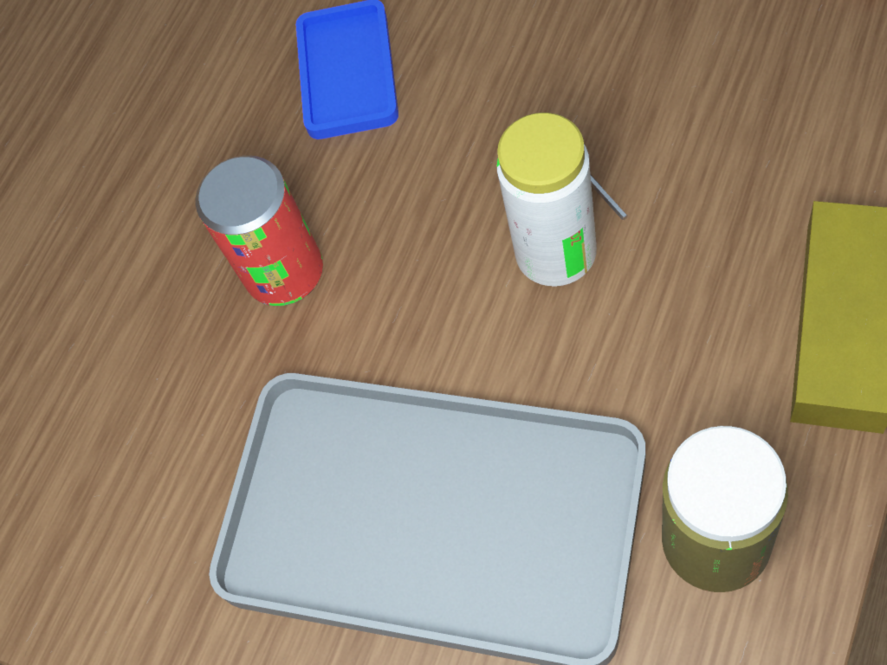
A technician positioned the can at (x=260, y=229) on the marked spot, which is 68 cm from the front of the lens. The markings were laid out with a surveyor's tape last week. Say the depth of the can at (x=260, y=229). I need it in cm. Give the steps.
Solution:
Depth = 68.0 cm (from the question)
No estimate is needed, so the answer is 68.0 cm.
